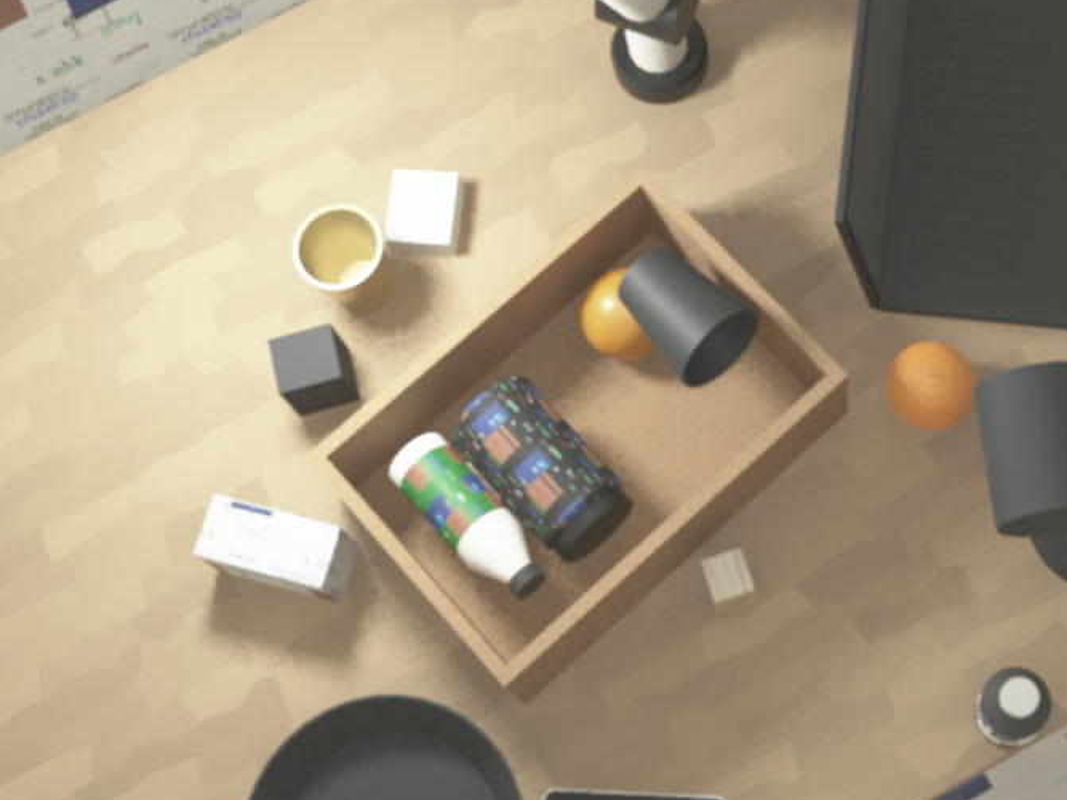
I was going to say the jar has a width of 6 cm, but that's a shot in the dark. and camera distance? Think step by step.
Physical size ~ 8.2 cm
Edges: (505, 501), (578, 434)
Apparent size = sqrt((578 - 505)**2 + (501 - 434)**2) = 99 px
Focal length ~ 2050 px
Distance = focal length * physical size / apparent size = 2050 * 8.2 / 99 = 169.8 cm
